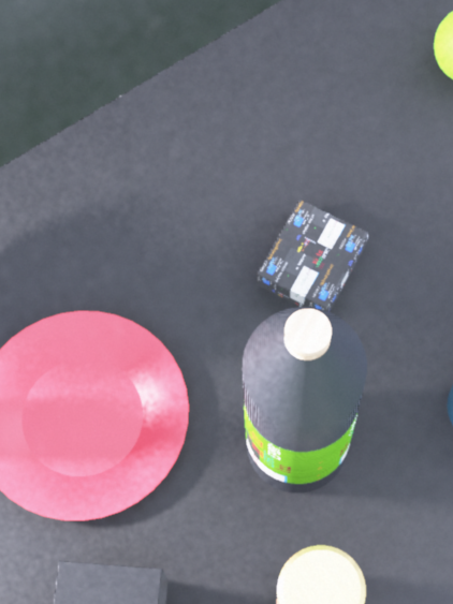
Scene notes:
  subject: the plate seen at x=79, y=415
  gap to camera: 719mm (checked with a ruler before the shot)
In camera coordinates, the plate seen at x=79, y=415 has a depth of 719mm.
